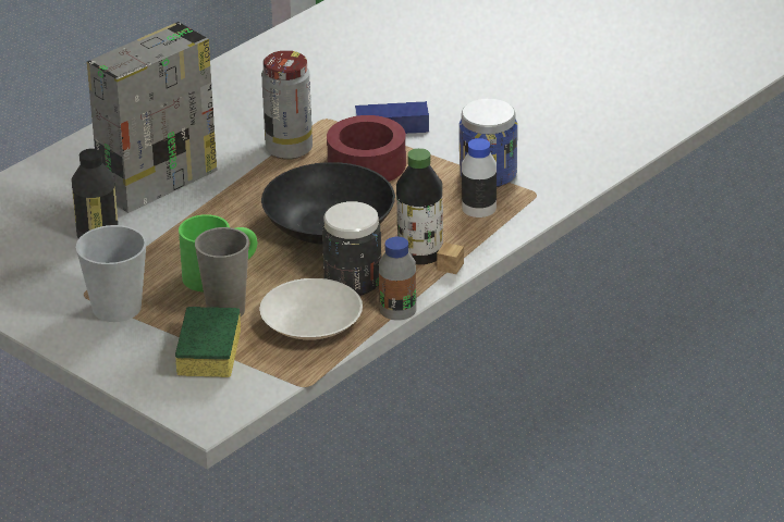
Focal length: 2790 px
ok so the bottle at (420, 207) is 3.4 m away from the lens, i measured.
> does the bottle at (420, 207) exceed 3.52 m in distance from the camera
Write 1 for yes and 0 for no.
0
